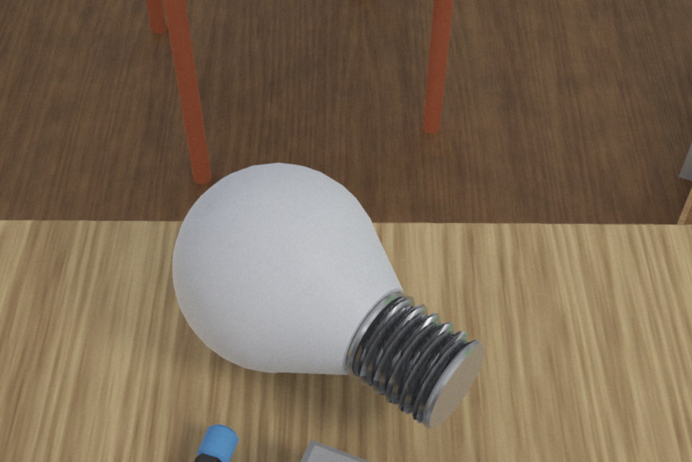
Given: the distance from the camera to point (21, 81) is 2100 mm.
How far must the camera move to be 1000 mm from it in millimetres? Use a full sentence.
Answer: That would be 1100 mm.
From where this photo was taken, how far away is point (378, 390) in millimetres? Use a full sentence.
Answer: The camera is separated from point (378, 390) by 310 mm.
